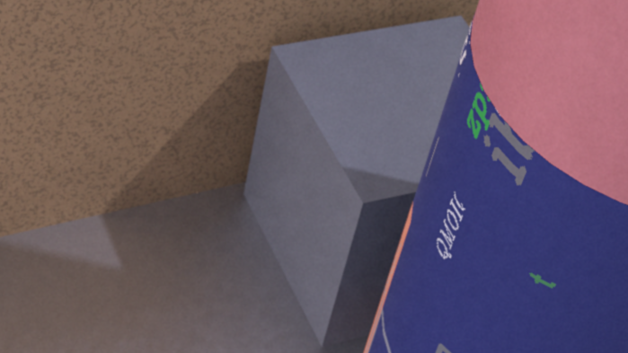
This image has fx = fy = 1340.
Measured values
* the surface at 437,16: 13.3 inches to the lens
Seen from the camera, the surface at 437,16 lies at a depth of 13.3 inches.
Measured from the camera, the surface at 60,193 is 12.8 inches away.
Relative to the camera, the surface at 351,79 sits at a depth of 12.2 inches.
